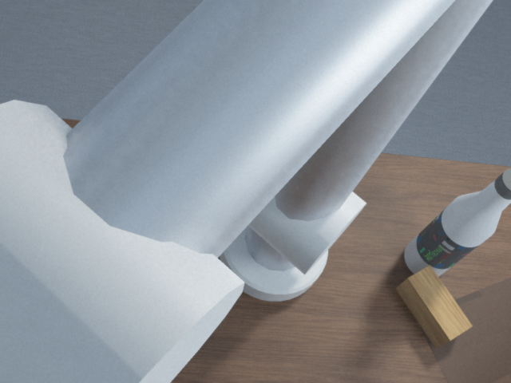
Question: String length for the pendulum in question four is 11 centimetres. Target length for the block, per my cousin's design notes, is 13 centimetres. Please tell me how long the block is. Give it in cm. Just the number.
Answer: 9

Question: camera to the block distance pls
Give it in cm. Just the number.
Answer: 83.7

